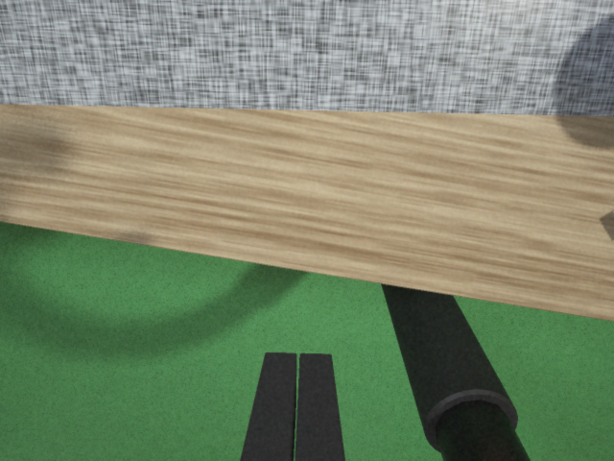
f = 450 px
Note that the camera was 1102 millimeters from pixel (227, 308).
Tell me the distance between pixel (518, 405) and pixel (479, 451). About 1052 millimeters.
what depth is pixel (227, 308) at 1102 millimeters.
